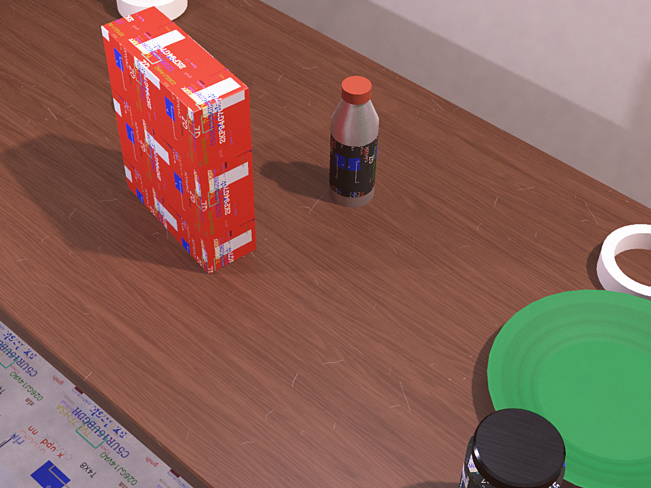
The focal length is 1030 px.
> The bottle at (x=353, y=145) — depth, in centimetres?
105.3
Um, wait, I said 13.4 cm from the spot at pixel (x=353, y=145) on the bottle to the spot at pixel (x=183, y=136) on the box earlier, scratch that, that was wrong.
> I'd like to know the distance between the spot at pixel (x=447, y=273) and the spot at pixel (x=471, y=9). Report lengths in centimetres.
59.7
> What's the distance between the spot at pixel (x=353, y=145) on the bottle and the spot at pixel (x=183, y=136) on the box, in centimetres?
19.7
